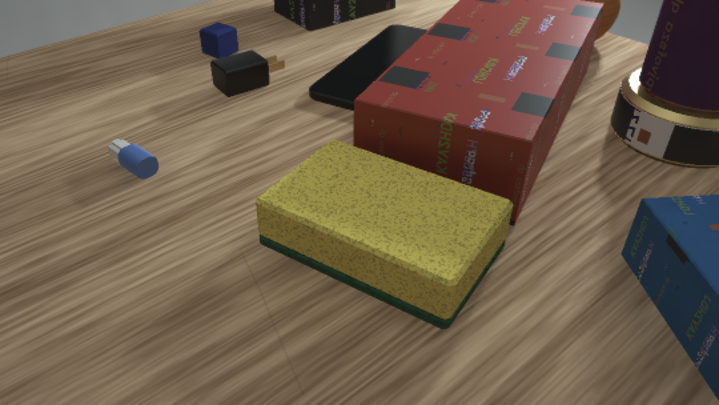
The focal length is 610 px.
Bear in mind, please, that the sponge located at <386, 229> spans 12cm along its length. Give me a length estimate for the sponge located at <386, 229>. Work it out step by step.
Real span ~ 12.0 cm (as stated)
Answer: 12.0 cm
